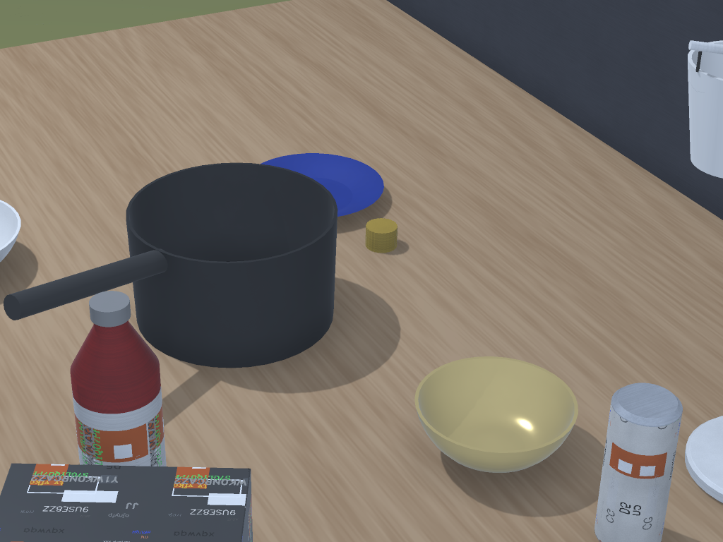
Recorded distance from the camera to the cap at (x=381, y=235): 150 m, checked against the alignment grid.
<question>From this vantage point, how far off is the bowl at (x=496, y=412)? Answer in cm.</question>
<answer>126.9 centimeters</answer>
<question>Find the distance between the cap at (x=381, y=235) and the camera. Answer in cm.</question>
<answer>About 151.3 centimeters, going by the photo. Is 150 m a typo?</answer>
